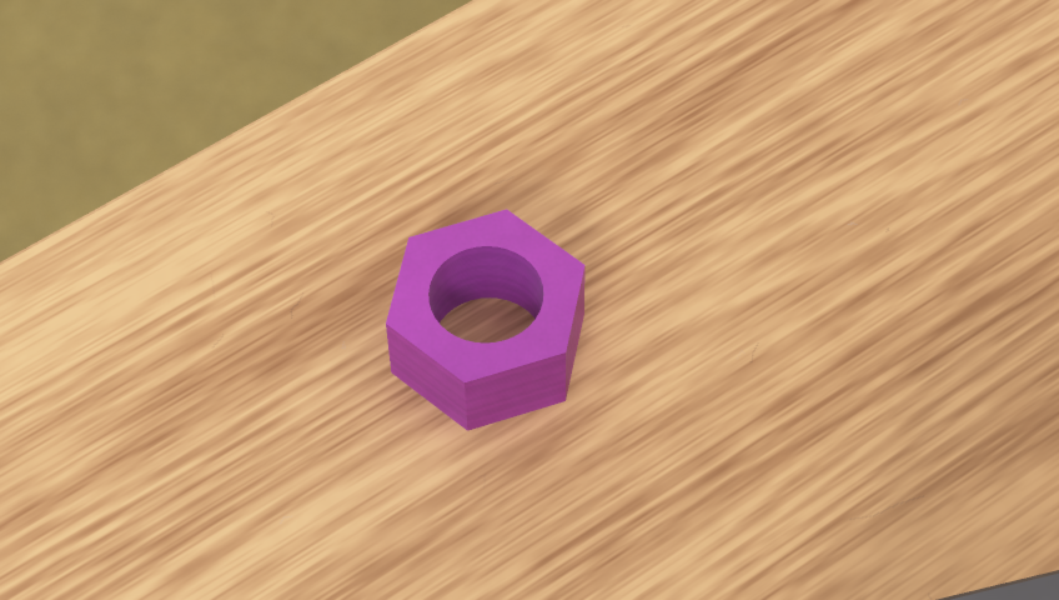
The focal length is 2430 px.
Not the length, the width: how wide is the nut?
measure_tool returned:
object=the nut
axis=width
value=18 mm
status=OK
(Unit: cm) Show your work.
Real span = 1.8 cm (given)
No estimate is needed, so the answer is 1.8 cm.
